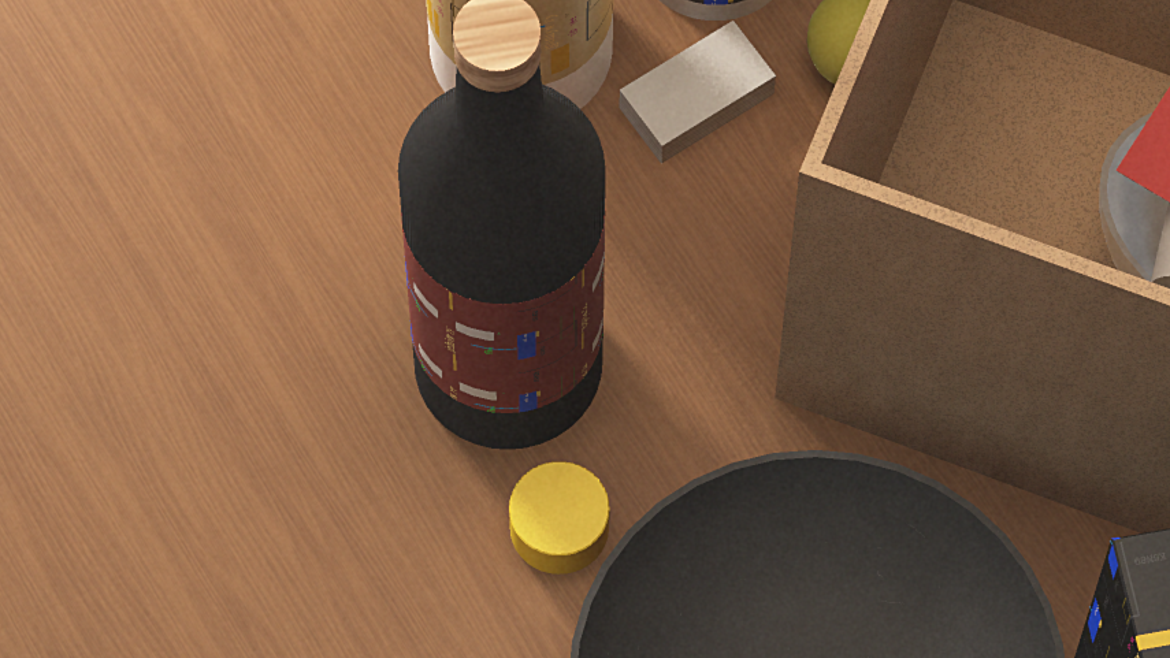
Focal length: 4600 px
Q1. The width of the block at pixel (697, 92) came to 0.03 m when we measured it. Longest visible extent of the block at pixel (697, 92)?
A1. It's 0.05 m long.

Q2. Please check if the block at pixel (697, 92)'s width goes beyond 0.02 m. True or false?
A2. True.

